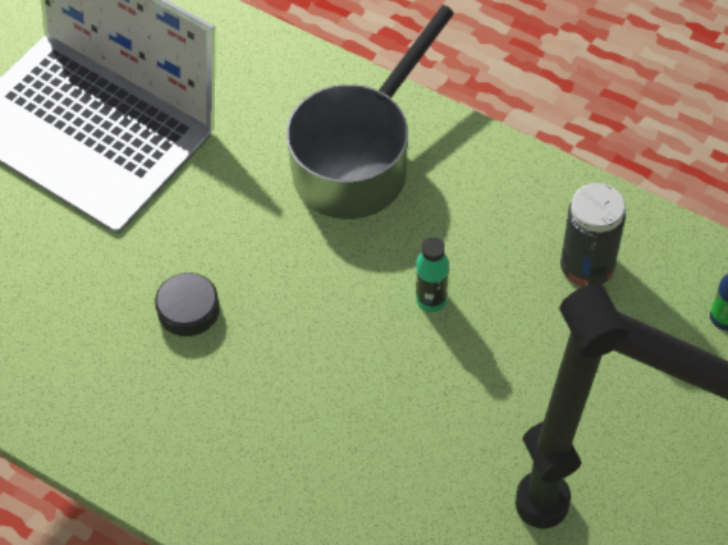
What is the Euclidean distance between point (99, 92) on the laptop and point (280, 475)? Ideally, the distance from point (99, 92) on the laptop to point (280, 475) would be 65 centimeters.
About 68 centimeters.
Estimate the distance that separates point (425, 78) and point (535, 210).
About 129 centimeters.
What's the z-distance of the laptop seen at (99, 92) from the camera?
About 233 centimeters.
